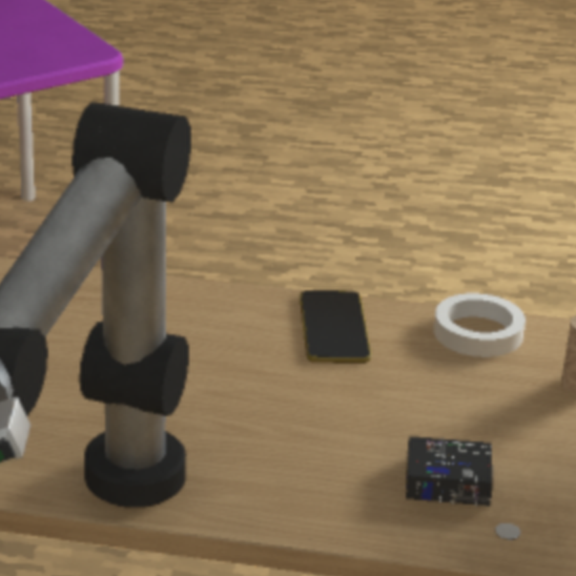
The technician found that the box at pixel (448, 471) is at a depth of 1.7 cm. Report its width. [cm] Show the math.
1.7 cm can't be right, so I'll go by the picture.
Depth ≈ 168.5 cm
Edge pixels: (405, 467), (491, 474)
Apparent size = √((491 − 405)² + (474 − 467)²) = 86 px
Focal length ≈ 1670 px
Real size = depth × apparent size / focal length = 168.5 × 86 / 1670 = 8.7 cm
